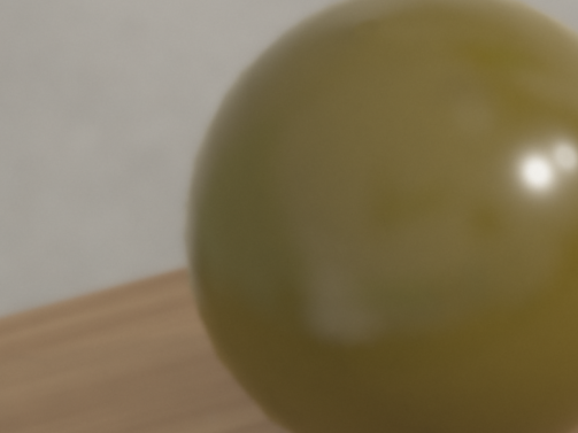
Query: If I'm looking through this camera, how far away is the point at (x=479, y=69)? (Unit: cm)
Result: 18.2 cm
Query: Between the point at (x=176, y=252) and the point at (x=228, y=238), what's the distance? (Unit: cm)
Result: 40 cm
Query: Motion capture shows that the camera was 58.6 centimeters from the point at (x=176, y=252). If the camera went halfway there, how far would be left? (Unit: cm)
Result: 29.3 cm
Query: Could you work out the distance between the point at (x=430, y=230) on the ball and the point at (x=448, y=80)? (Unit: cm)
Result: 1.6 cm
